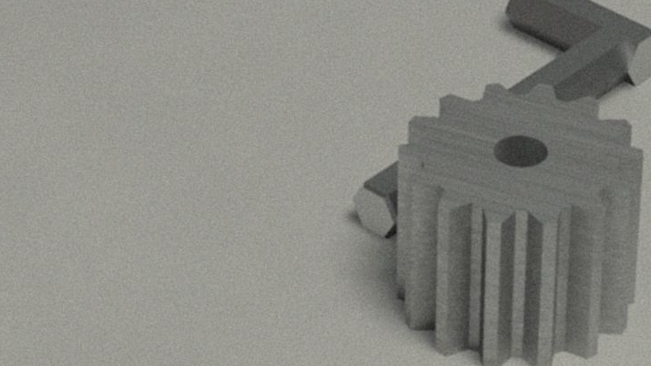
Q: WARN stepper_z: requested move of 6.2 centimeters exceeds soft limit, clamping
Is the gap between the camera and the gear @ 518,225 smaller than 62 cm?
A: yes
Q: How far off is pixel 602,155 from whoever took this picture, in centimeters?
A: 40.4 cm
